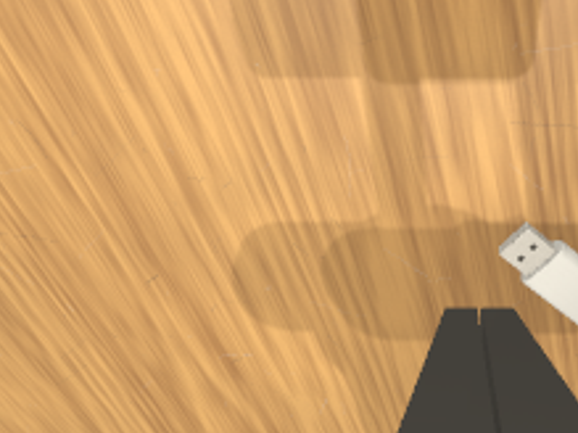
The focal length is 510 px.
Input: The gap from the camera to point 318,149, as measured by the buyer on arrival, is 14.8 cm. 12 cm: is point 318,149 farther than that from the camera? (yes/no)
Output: Yes.
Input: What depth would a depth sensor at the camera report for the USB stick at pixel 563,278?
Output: About 13.6 cm.
